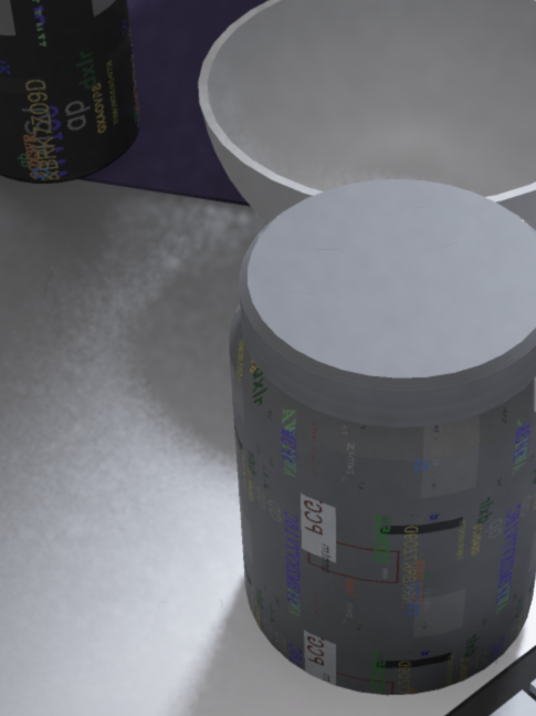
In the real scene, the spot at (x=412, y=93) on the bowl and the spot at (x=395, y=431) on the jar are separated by 26.3 centimetres, point to point.
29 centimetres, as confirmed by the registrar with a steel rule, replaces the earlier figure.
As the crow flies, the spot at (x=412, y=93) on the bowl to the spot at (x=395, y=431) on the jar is 29 centimetres.
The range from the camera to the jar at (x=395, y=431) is 37 centimetres.
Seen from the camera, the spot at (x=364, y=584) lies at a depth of 40.4 centimetres.
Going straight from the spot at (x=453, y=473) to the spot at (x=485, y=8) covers 29.3 centimetres.
